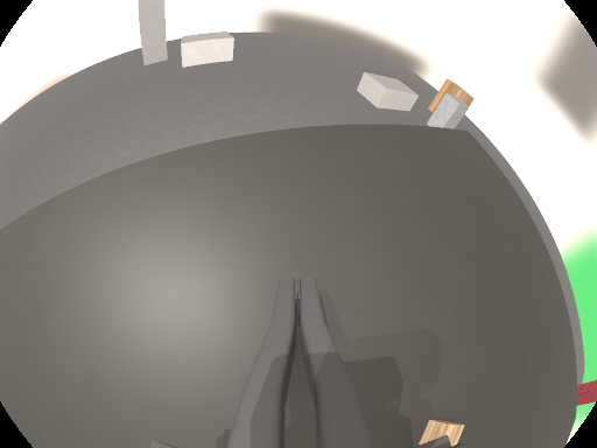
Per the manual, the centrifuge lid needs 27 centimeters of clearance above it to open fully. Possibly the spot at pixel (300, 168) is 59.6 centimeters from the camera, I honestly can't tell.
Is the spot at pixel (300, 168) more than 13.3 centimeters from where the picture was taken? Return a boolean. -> True
